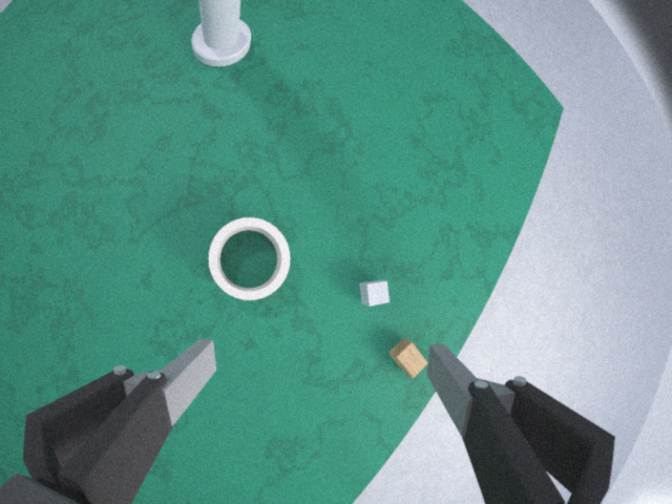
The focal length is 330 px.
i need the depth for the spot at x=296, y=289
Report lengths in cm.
Approx. 43.4 centimetres.
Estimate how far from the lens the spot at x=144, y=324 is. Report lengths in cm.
Approx. 37.5 centimetres.
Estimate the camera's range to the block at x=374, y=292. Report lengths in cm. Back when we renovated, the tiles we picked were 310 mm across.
Approx. 43.3 centimetres.
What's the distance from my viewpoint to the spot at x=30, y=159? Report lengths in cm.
Approx. 32.4 centimetres.
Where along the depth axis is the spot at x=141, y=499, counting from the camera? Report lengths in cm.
Approx. 35 centimetres.
